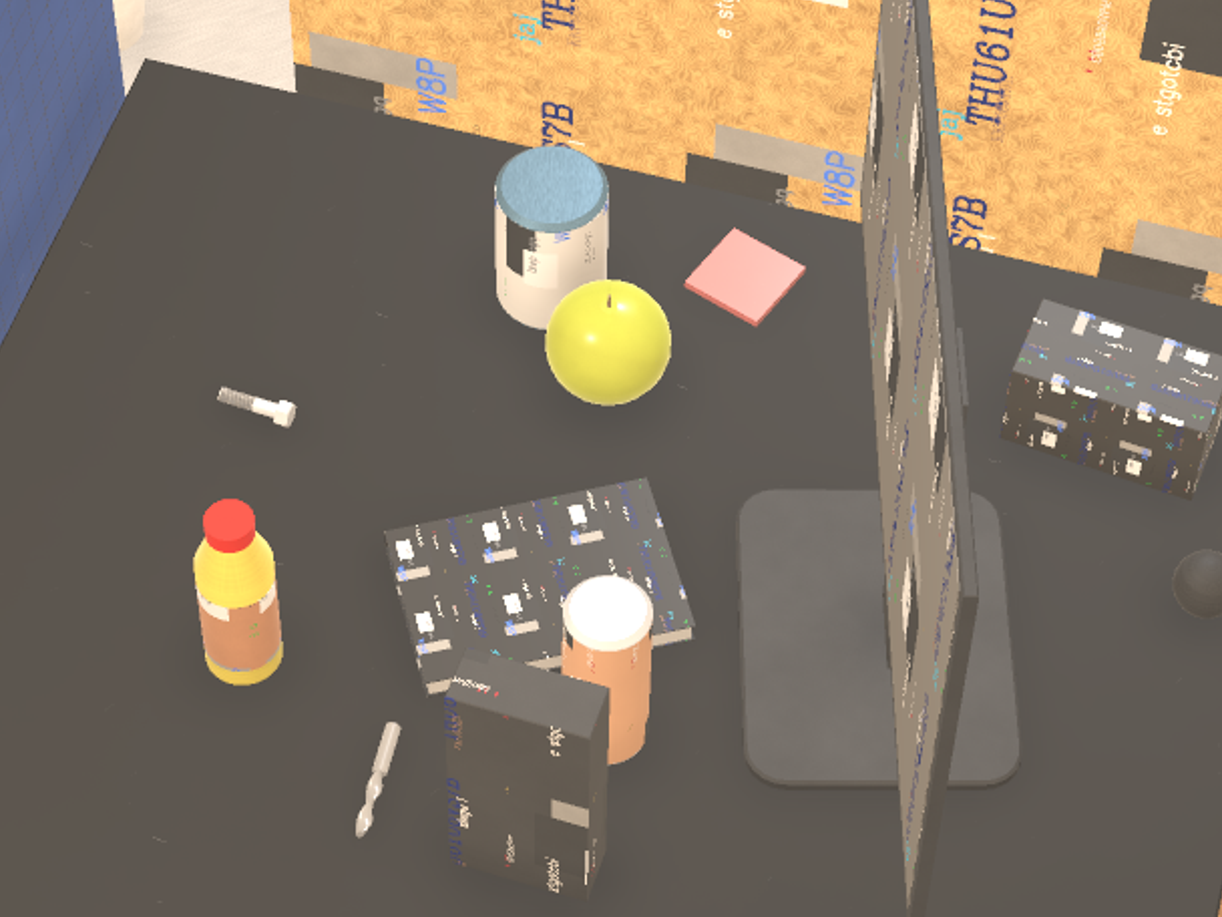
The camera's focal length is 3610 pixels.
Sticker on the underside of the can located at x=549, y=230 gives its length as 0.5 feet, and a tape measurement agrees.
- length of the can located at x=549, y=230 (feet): 0.5
